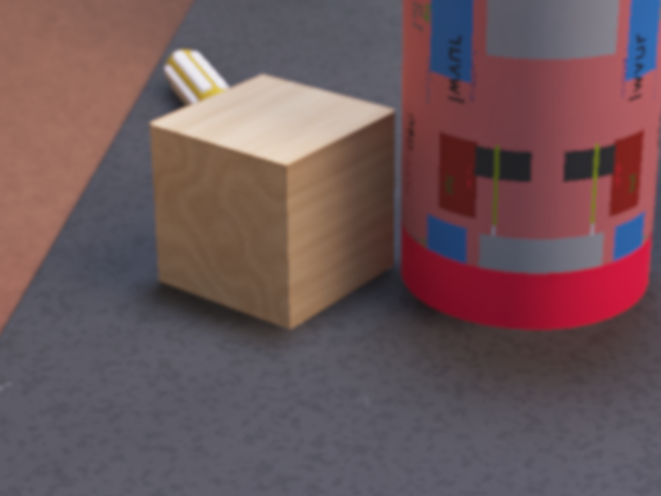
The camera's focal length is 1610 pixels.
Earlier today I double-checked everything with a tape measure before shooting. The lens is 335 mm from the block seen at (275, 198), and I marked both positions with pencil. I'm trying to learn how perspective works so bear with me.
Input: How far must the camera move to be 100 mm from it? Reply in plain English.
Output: That comes to 235 mm.
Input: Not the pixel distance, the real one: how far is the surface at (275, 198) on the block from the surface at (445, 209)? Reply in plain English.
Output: 37 mm
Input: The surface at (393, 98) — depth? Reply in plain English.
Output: That's 471 mm.
